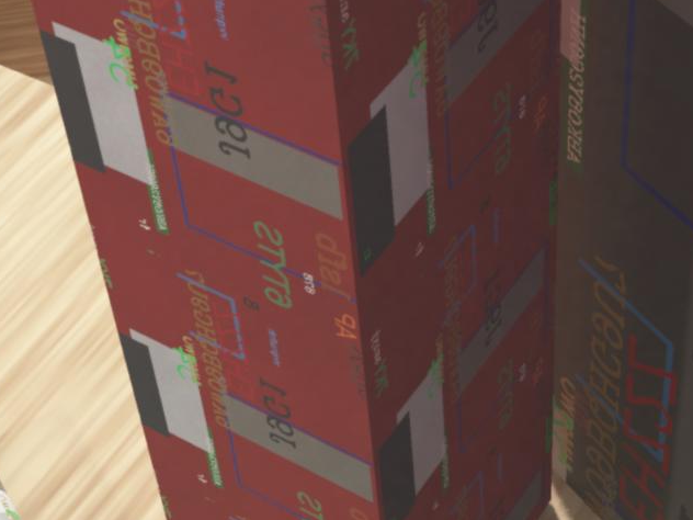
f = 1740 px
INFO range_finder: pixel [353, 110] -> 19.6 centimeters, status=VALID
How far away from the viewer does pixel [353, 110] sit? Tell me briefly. Pixel [353, 110] sits 19.6 centimeters from the camera.
